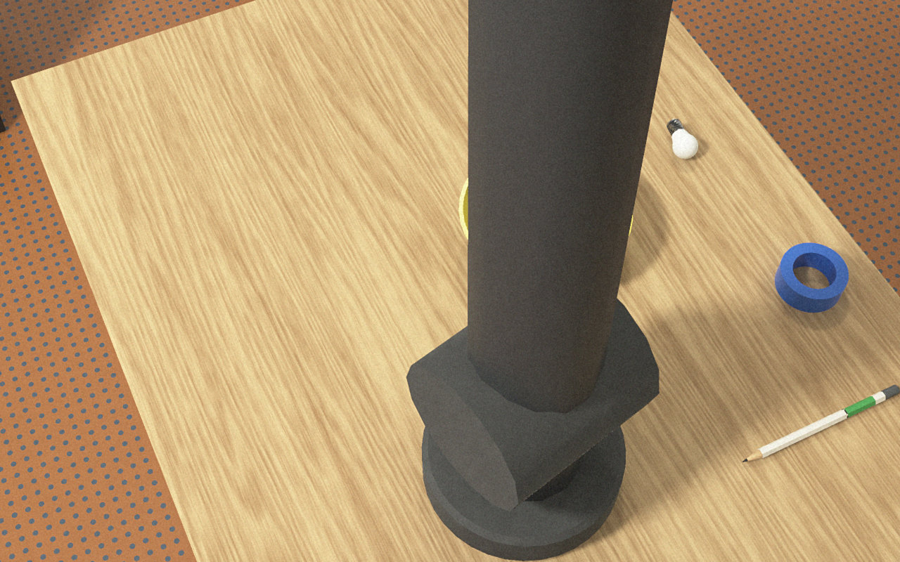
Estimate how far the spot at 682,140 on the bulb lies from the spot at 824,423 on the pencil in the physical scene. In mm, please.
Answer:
253mm
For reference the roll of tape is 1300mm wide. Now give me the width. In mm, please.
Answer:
It looks closer to 49mm, so I'd double-check that 1300mm.
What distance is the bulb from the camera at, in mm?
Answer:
971mm
